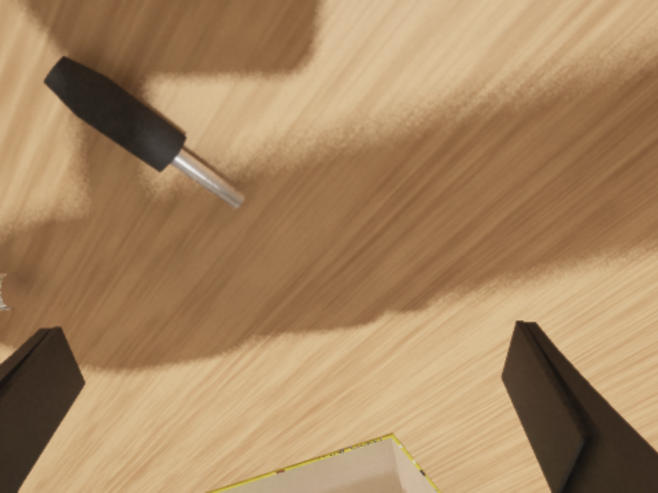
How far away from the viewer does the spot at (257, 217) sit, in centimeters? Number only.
10.8
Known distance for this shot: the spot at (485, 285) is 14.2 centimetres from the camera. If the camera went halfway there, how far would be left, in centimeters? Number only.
7.1
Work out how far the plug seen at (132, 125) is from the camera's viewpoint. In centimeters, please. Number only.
8.7
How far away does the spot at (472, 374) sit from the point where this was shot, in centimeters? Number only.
17.6
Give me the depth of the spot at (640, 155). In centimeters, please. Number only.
11.5
